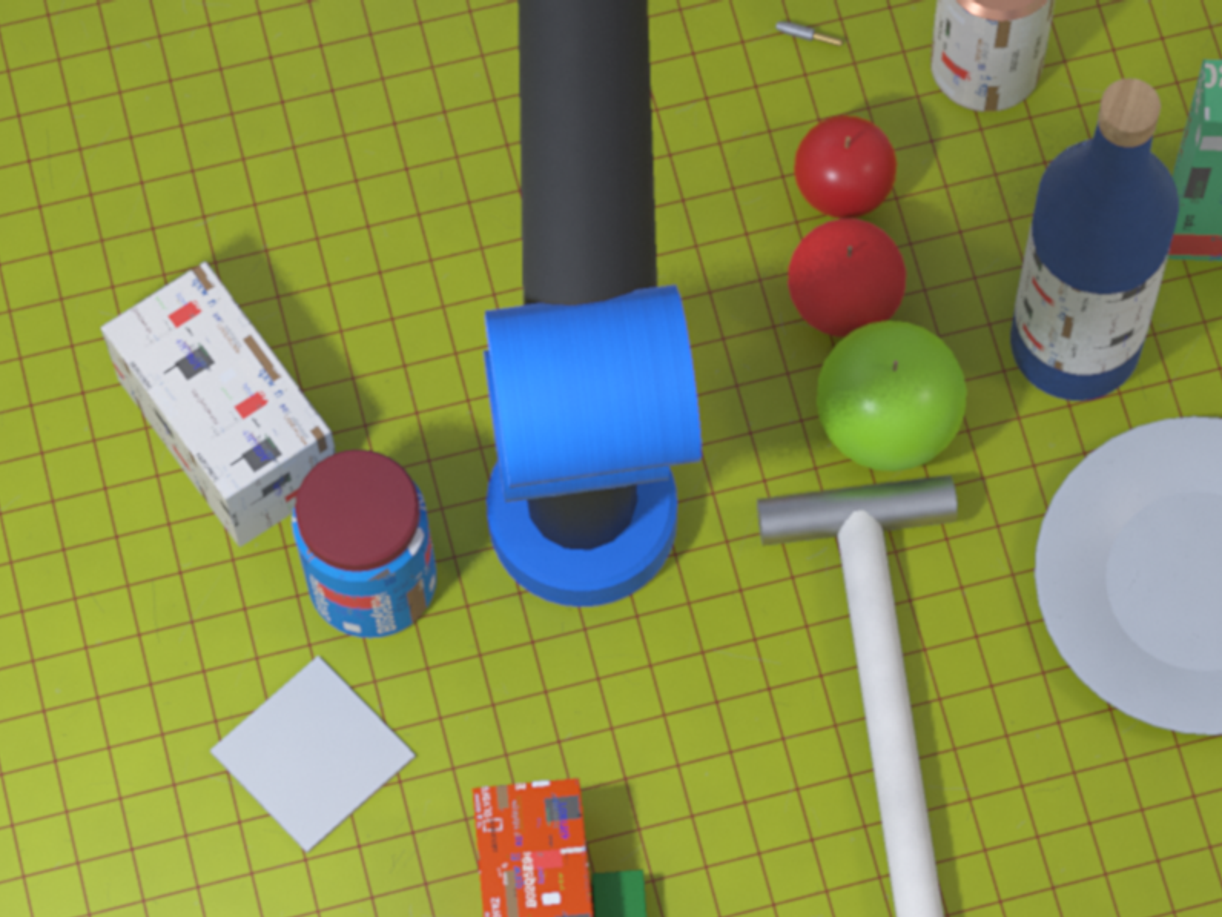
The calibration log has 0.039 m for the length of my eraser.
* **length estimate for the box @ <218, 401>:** 0.14 m.
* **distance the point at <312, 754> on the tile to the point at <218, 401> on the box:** 0.2 m.
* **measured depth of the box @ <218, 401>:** 2.22 m.
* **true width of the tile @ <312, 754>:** 0.08 m.
